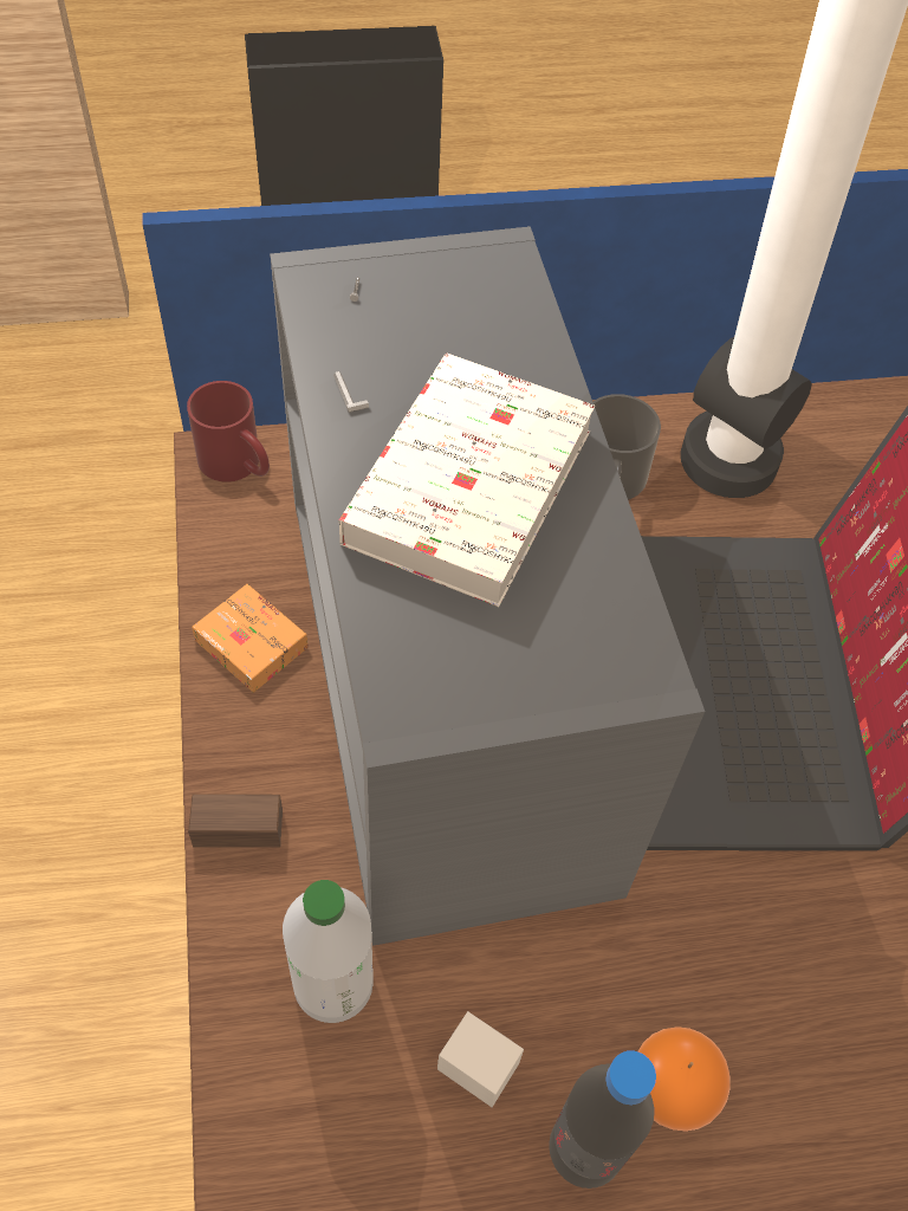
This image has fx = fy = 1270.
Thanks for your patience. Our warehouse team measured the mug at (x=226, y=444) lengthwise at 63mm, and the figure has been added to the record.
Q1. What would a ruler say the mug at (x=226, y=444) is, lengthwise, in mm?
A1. 63

